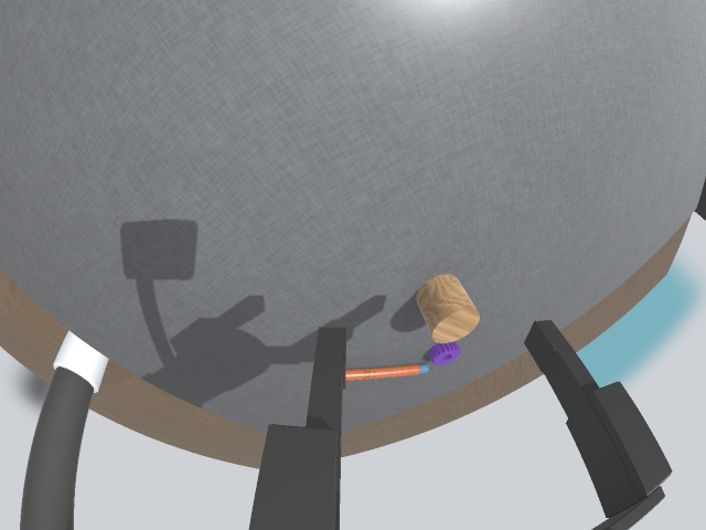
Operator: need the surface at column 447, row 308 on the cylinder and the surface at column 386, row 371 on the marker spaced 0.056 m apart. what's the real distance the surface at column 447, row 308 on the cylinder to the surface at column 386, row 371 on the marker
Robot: roughly 0.152 m
